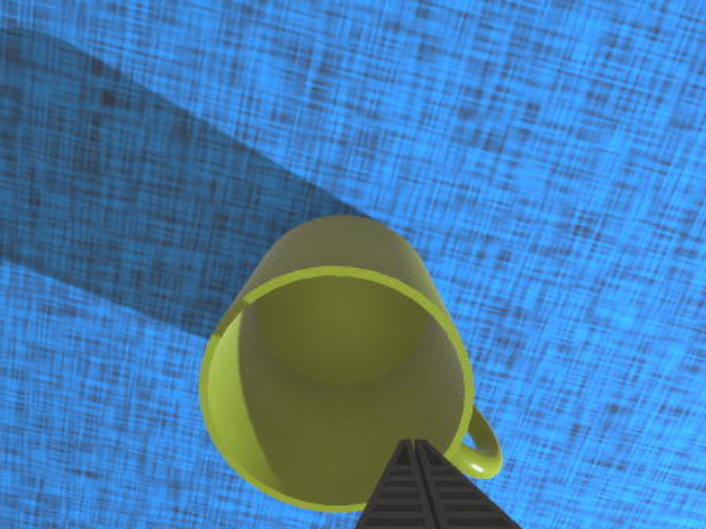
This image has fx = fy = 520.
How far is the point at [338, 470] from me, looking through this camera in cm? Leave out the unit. 19.9
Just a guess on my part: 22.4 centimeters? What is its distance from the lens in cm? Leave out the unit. 19.9
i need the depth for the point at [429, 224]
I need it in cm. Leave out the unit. 24.7
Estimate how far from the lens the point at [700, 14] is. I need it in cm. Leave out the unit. 22.4
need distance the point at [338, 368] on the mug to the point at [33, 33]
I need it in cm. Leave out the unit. 20.6
